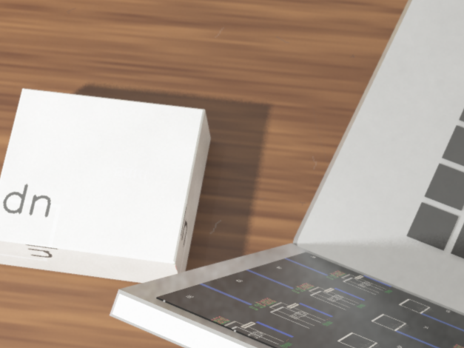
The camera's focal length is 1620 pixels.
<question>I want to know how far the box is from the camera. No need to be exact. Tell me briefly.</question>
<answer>About 66 centimeters from the camera.</answer>
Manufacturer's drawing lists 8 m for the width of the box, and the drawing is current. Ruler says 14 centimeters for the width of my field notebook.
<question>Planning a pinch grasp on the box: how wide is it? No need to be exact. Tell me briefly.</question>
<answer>It looks closer to 8 centimeters, so I'd double-check that 8 m.</answer>
